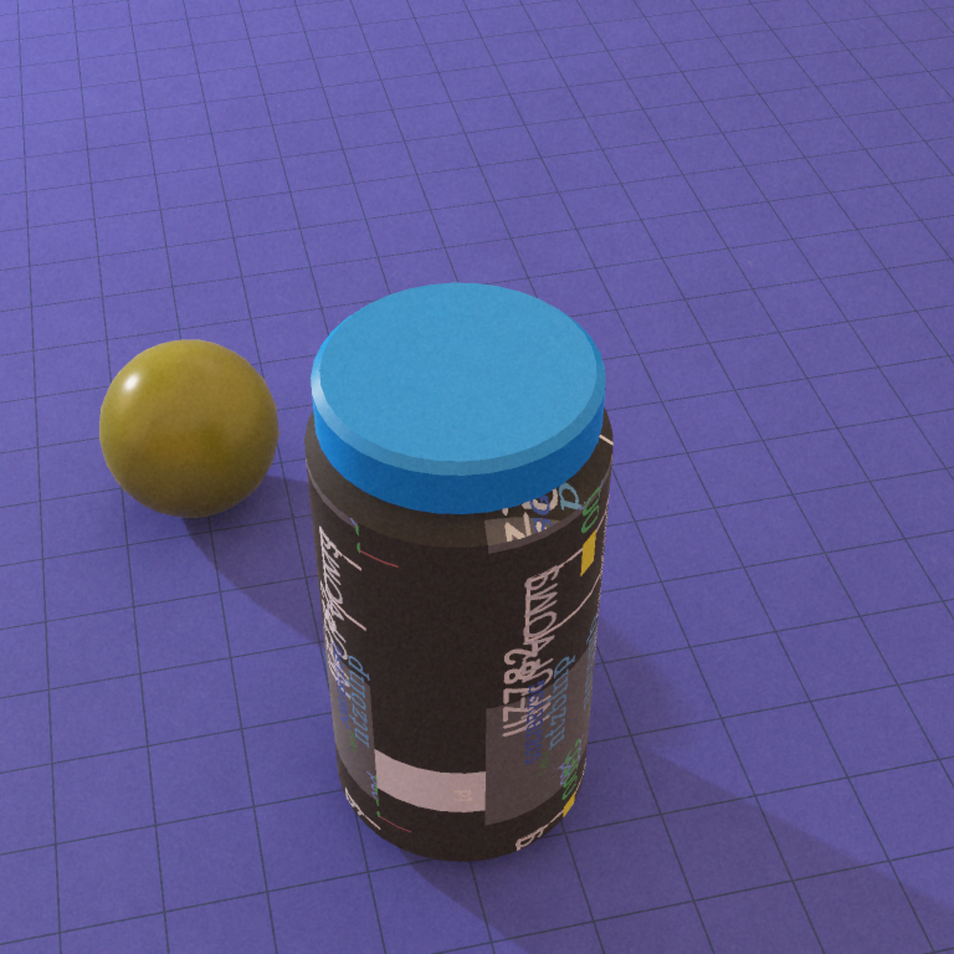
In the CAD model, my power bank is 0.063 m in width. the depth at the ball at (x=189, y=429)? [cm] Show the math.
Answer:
Real size ~ 5.5 cm
Edges: (99, 428), (277, 428)
Size in pixels = 277 - 99 = 178 px
Focal length ~ 1540 px
Depth = focal length * real size / size in pixels = 1540 * 5.5 / 178 = 47.6 cm
